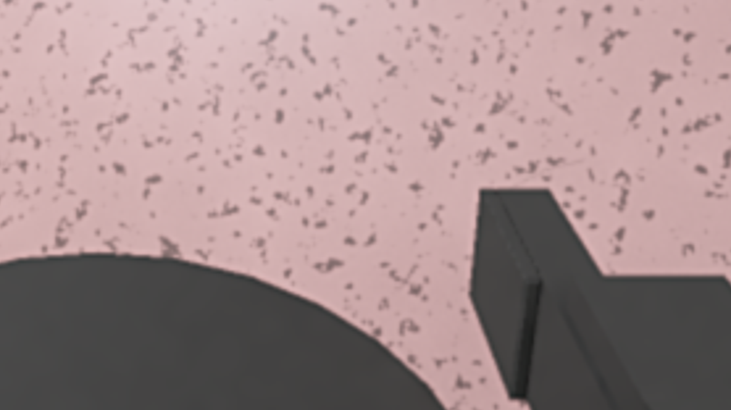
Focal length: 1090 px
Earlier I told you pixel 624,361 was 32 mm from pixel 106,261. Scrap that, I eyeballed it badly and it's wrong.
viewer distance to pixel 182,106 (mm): 283
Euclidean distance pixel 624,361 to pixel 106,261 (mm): 57
